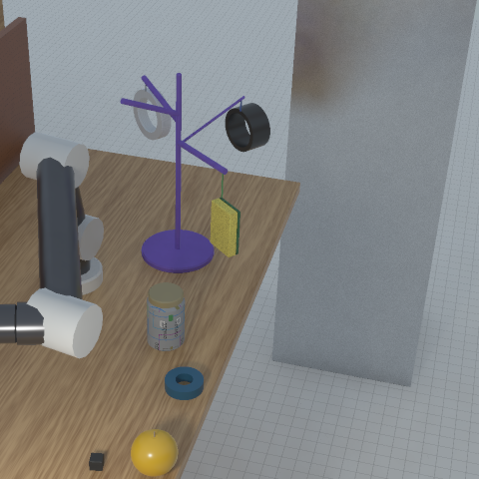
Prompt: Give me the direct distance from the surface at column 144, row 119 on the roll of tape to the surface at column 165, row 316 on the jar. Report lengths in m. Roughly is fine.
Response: 0.5

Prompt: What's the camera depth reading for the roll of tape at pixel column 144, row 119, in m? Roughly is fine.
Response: 2.2

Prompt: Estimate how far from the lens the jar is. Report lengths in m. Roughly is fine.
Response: 1.9

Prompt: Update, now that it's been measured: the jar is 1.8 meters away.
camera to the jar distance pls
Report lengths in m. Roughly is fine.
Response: 1.8

